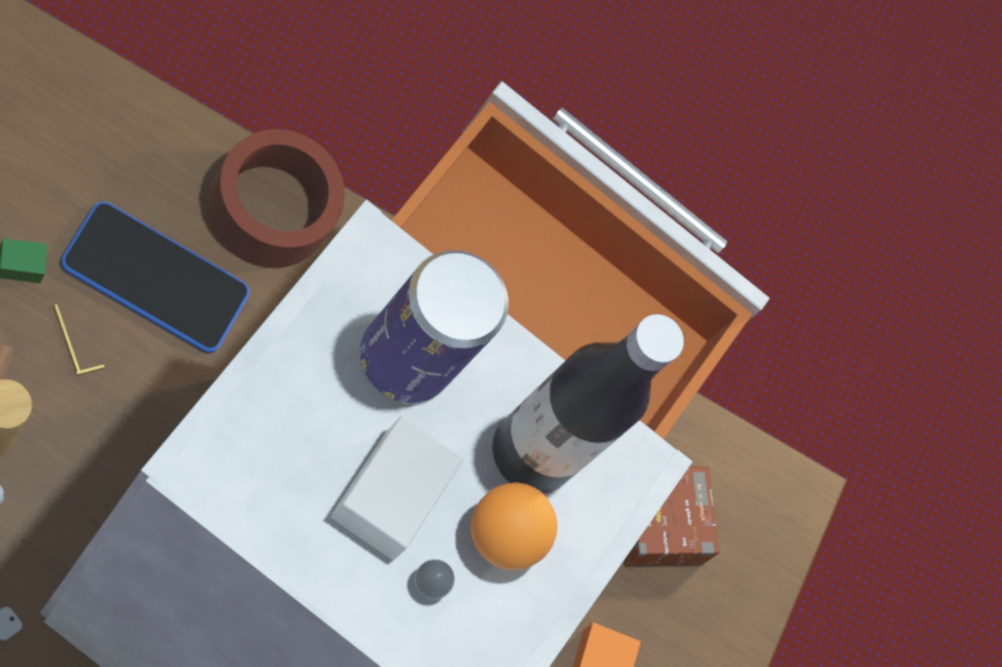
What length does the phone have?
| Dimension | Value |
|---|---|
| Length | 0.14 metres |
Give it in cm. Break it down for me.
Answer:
True span = 14.0 cm (from the question)
No estimate is needed, so the answer is 14.0 cm.
